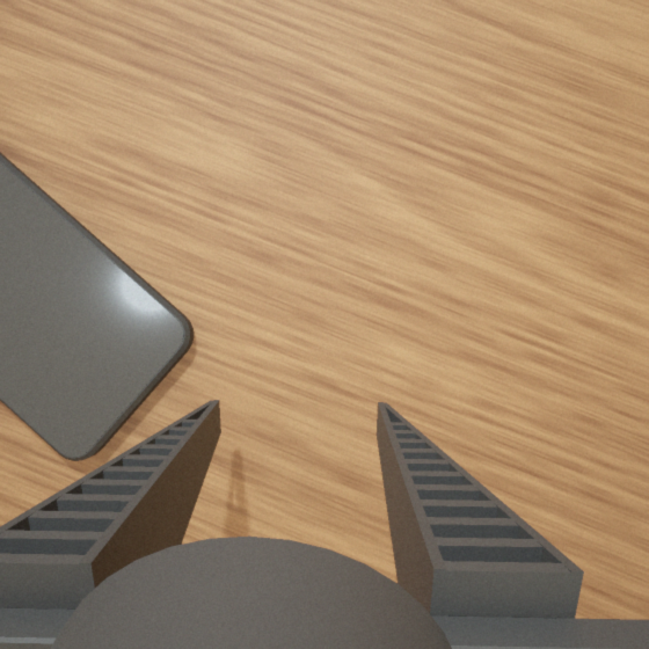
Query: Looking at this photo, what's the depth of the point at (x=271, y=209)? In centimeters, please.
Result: roughly 18.4 cm
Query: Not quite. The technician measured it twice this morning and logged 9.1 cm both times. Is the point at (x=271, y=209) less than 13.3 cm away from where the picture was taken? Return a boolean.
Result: true
